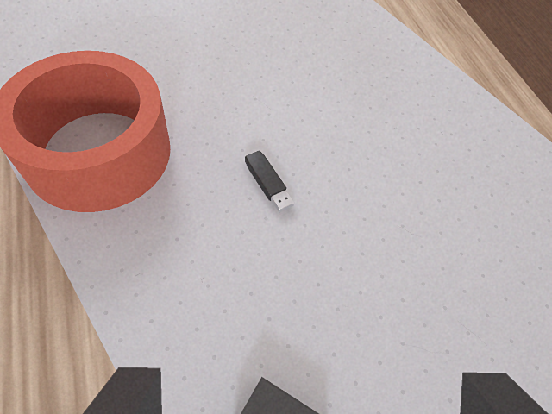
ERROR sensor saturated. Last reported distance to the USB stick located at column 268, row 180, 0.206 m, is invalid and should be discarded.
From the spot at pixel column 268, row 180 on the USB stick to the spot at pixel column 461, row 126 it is 0.177 m.
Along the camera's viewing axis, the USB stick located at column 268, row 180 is 0.295 m out.
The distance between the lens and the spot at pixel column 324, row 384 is 0.237 m.
